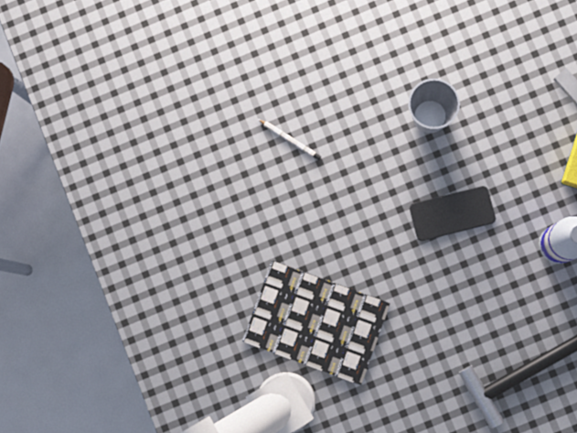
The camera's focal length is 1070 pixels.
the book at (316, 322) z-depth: 1.9 m
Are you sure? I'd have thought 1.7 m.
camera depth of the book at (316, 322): 1.9 m
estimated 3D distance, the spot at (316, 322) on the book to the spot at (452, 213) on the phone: 0.31 m
